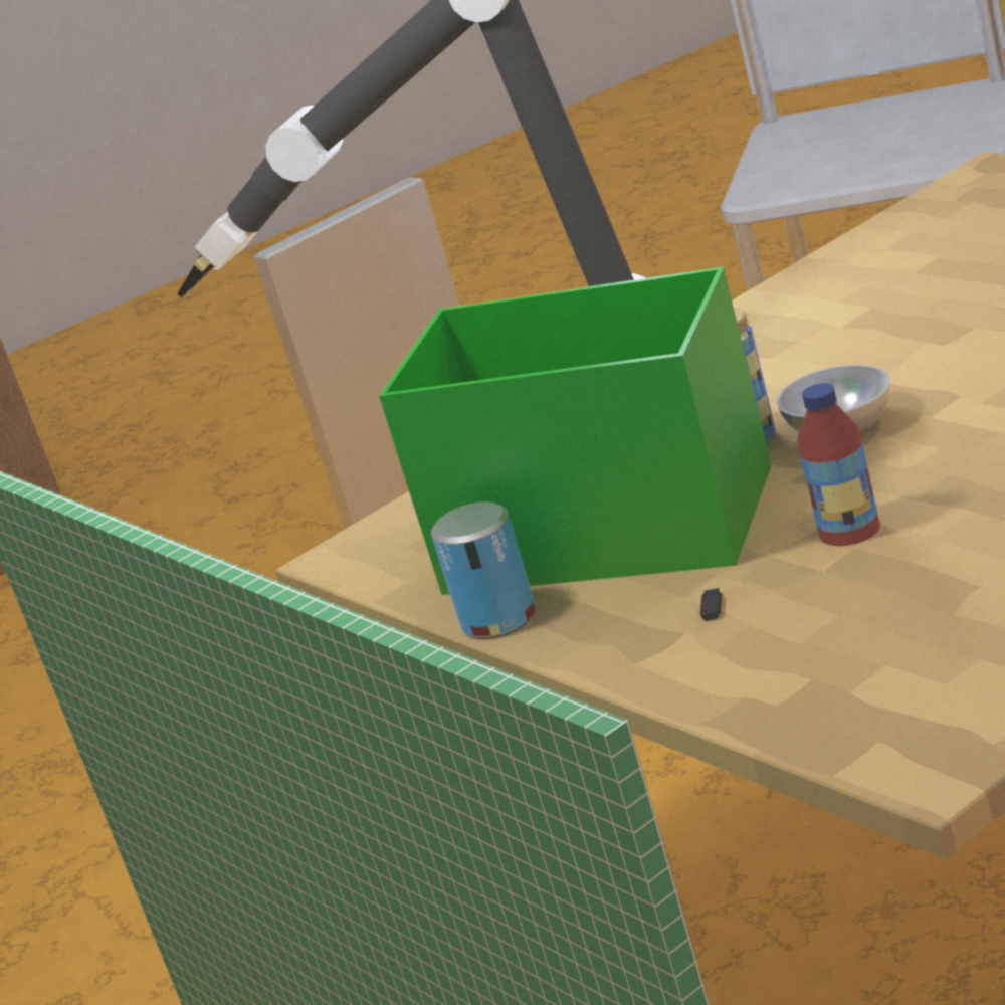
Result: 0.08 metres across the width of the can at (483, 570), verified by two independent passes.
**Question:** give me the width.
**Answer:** 0.08 metres

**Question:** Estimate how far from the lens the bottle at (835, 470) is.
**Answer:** 2.36 metres

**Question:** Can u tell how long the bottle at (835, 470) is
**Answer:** 0.17 metres

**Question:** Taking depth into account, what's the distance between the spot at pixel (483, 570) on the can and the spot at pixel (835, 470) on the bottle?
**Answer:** 0.37 metres

